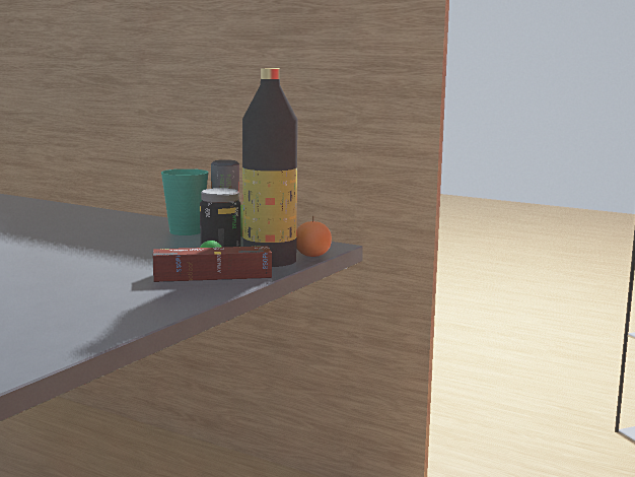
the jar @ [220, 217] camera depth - 1.41 m
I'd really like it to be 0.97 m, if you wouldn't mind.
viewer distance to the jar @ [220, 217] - 1.41 m
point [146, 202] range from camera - 2.18 m
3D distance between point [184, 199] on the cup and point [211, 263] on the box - 0.31 m
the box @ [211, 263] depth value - 1.27 m
